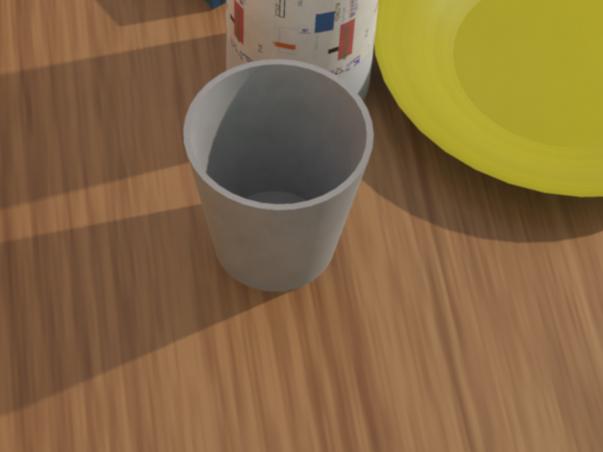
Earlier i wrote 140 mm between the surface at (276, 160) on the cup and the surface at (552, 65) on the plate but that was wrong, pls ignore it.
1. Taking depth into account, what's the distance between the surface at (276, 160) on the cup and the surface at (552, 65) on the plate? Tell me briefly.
The distance is about 169 mm.
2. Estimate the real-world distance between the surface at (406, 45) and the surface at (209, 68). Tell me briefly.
About 105 mm, straight-line.
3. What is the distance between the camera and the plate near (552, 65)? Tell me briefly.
Estimated at 877 mm.
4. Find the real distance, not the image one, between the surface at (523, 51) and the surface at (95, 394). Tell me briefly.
My estimate is 300 mm.
